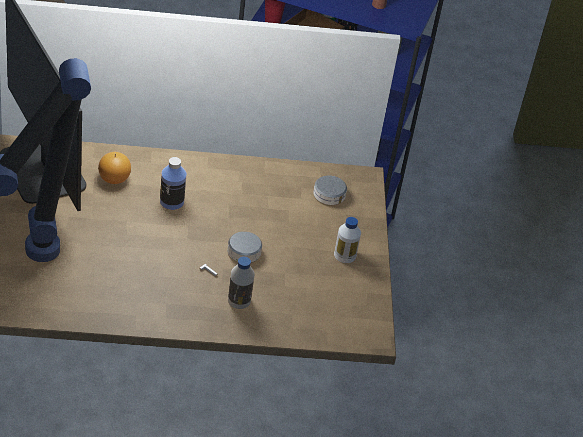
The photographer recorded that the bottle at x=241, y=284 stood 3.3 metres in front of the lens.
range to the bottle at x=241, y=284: 3.3 metres
